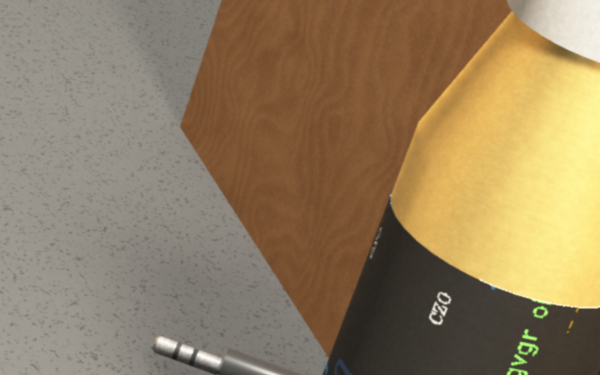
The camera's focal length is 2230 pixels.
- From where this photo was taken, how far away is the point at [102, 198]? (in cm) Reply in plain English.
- About 50.2 cm.
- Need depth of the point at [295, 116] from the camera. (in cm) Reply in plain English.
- Estimated at 49.6 cm.
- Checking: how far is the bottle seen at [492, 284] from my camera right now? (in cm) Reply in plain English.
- 34.3 cm or so.
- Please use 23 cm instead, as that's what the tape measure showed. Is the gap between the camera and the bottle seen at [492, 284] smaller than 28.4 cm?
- yes
